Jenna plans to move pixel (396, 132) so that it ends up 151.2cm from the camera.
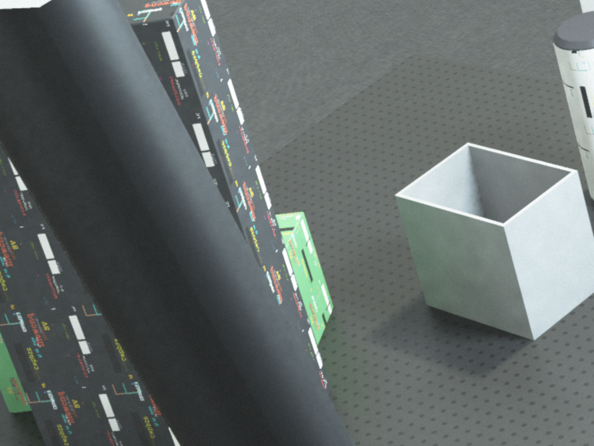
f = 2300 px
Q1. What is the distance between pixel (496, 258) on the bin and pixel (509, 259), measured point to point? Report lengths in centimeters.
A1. 1.3cm.

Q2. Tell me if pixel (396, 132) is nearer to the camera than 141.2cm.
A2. No.

